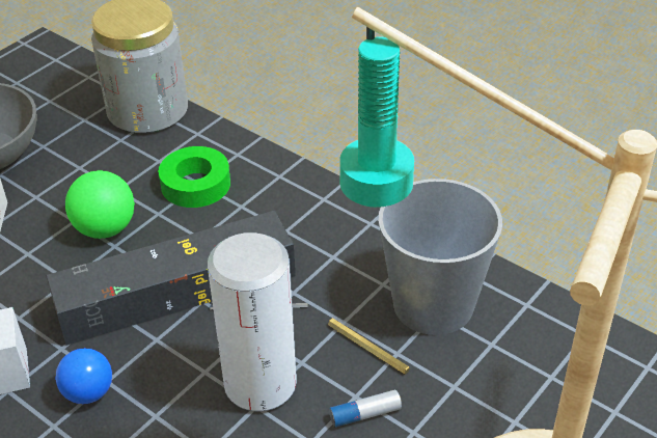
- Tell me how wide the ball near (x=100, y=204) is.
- 5.4 centimetres.
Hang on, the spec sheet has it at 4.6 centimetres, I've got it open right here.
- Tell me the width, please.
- 4.6 centimetres.
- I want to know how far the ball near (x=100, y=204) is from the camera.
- 71 centimetres.
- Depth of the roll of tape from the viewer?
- 75.6 centimetres.
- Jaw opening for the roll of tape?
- 5.3 centimetres.
